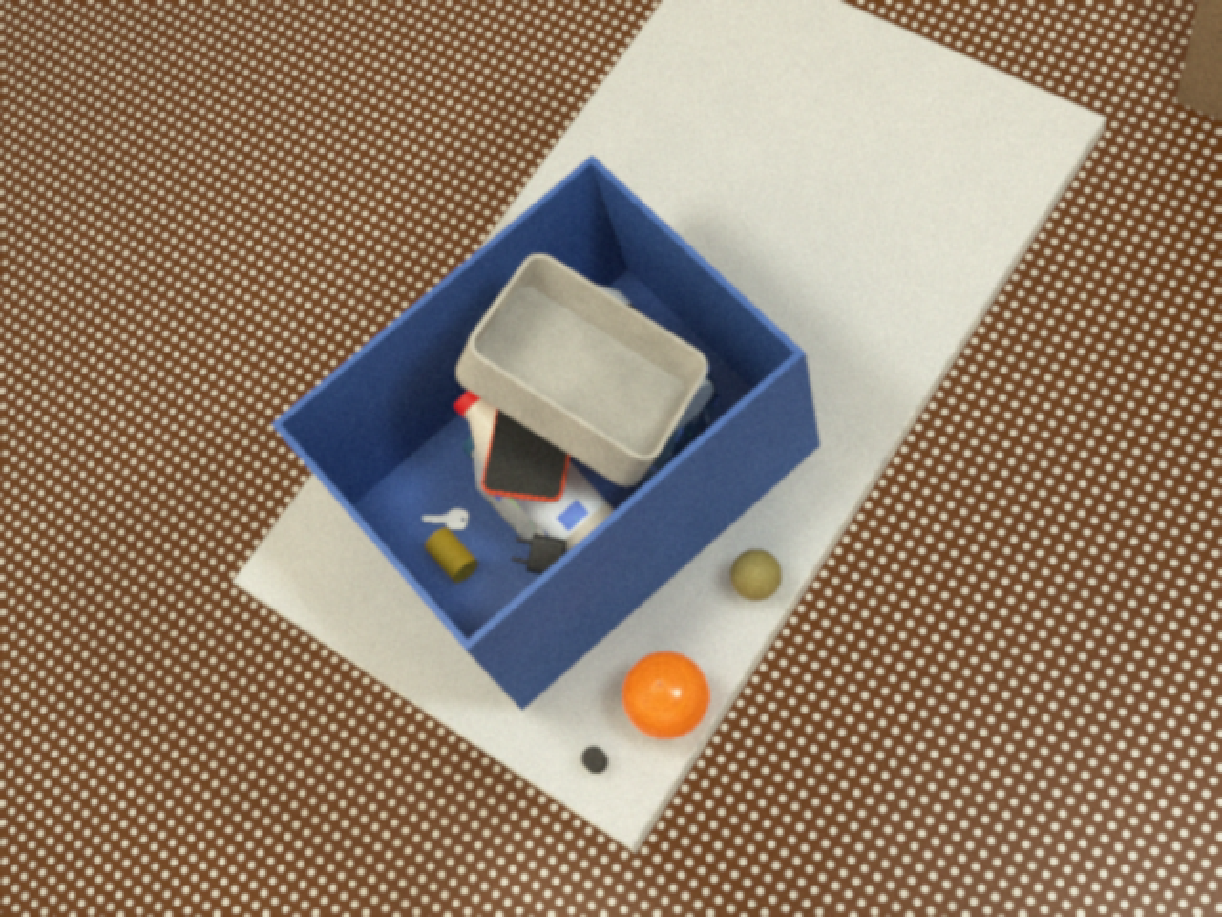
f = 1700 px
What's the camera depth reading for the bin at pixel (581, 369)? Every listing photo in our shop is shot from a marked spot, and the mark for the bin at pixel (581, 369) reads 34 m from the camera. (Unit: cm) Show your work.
34 m can't be right, so I'll go by the picture.
Physical size ≈ 20.1 cm
Endpoints: (489, 310), (673, 427)
Size in the image = √((673 − 489)² + (427 − 310)²) = 218 px
Depth = focal length × physical size / size in the image = 1700 × 20.1 / 218 = 156.7 cm
